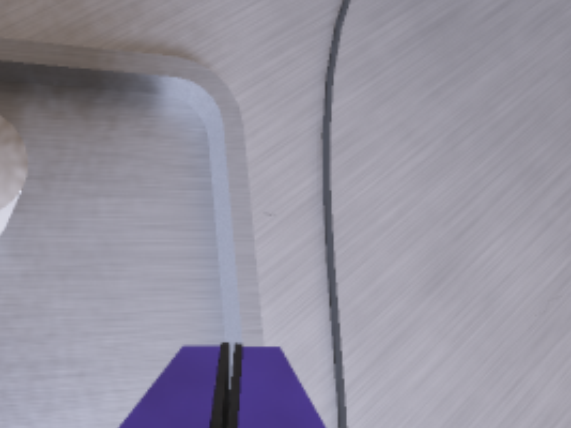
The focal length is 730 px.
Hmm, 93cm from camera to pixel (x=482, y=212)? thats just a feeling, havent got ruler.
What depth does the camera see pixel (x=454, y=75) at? 33.1cm
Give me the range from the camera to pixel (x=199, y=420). 8.4cm
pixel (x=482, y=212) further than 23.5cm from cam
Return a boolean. true
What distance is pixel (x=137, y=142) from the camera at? 25.3cm
